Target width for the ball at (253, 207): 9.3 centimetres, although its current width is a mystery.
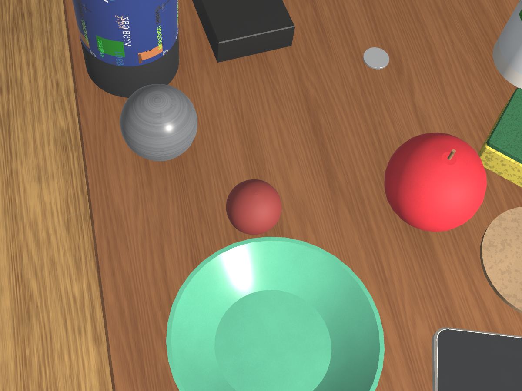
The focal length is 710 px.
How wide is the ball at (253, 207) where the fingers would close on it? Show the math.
Depth ≈ 49.8 cm
Endpoints: (234, 226), (273, 187)
Span in pixels = sqrt((273 - 234)^2 + (226 - 187)^2) = 55 px
Actual span = depth * span in pixels / focal length = 49.8 * 55 / 710 = 3.9 cm
